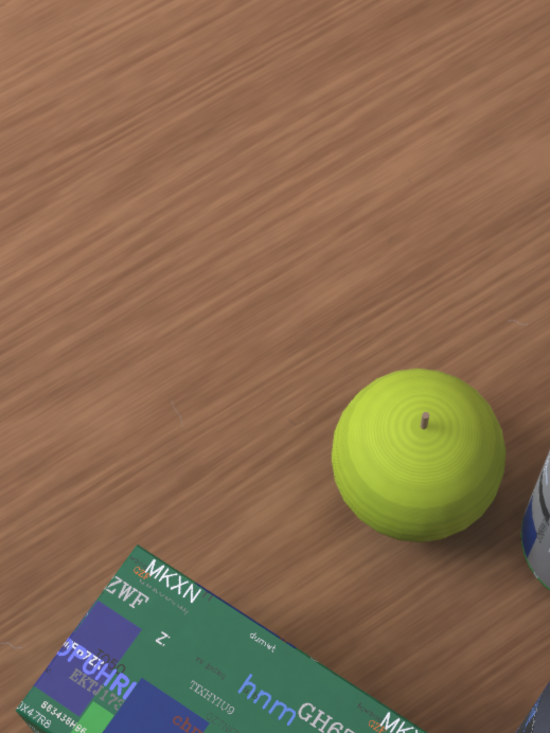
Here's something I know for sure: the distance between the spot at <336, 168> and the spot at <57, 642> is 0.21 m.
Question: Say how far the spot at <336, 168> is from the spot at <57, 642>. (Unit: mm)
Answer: 210mm

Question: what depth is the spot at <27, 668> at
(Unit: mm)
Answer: approximately 538mm

